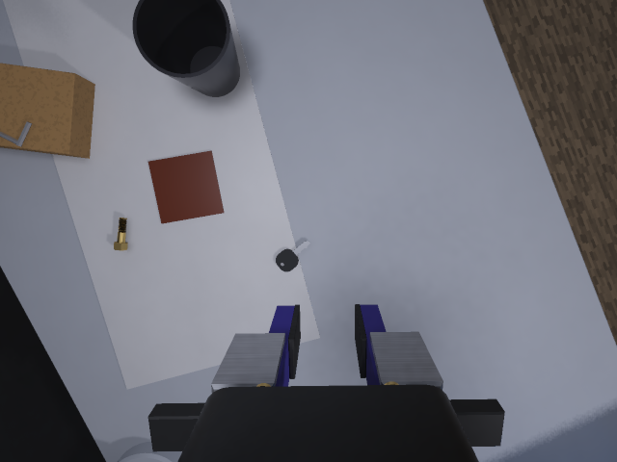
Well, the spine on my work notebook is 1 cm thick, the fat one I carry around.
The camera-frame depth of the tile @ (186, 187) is 39.8 cm.
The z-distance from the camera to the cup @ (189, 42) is 36.7 cm.
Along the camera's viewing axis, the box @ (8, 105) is 36.5 cm out.
